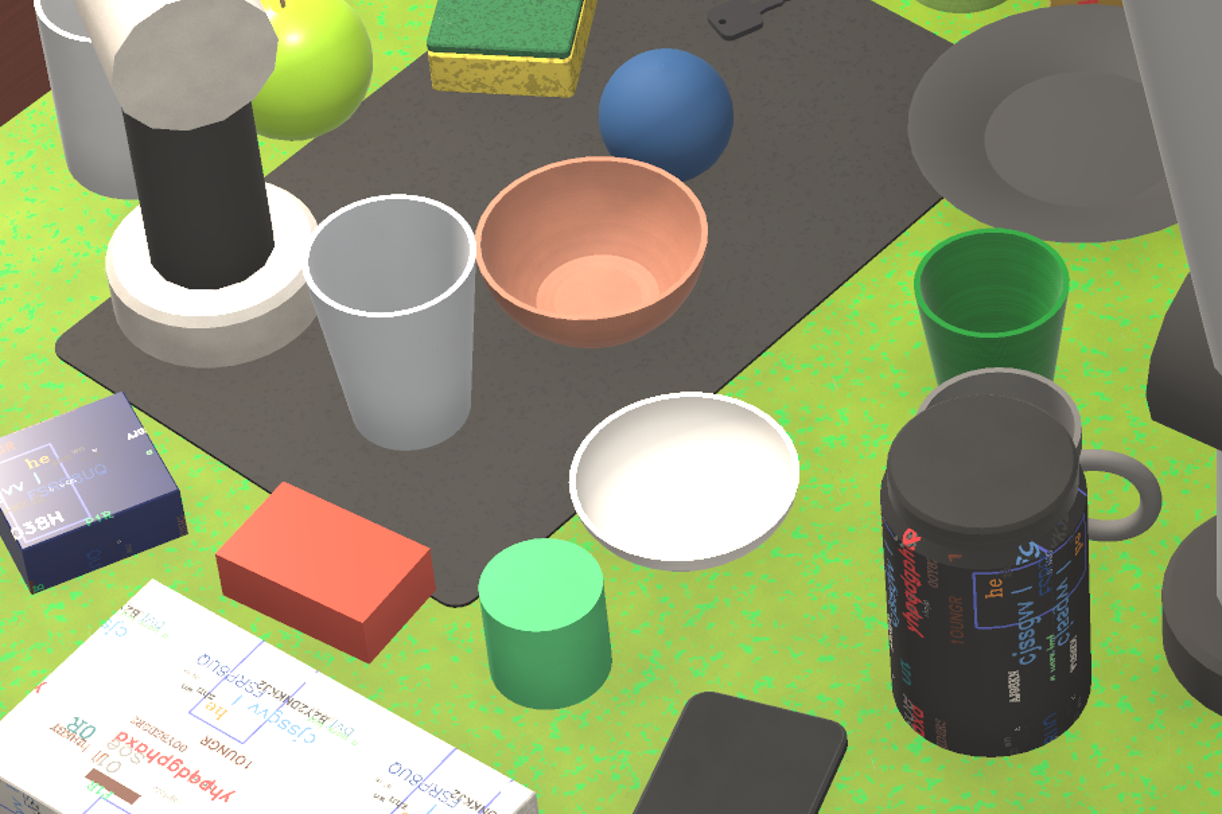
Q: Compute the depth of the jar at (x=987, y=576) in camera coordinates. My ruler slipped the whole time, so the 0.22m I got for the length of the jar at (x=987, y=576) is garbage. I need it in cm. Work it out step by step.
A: True size ≈ 16.5 cm
Edge pixels: (979, 396), (994, 756)
Size in the image = √((994 − 979)² + (756 − 396)²) = 360 px
Focal length ≈ 5290 px
Distance = focal length × true size / size in the image = 5290 × 16.5 / 360 = 242.5 cm
